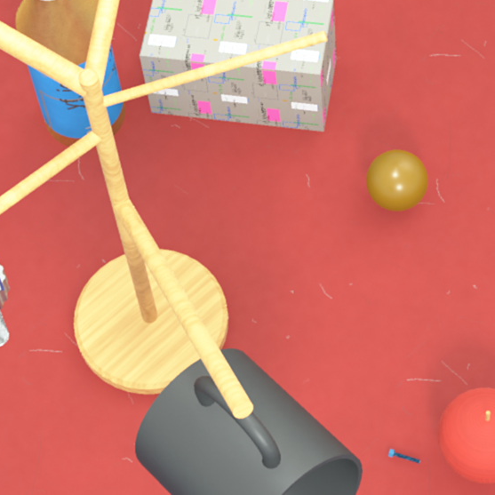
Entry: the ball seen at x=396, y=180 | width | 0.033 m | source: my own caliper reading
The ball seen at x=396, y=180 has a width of 0.033 m.
